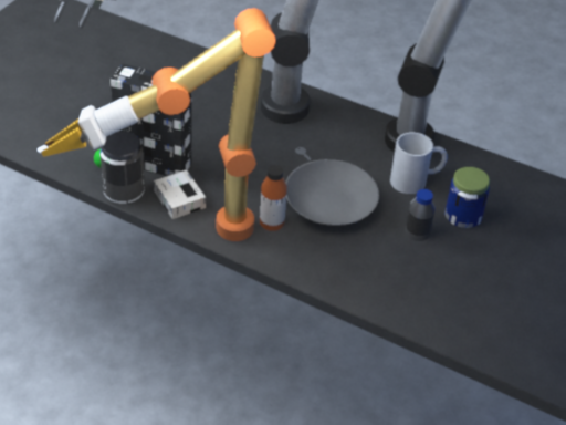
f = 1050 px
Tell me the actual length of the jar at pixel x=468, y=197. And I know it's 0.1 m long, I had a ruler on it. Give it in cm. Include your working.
Physical span = 10.0 cm, as given
There's nothing to calculate: the length is 10.0 cm.
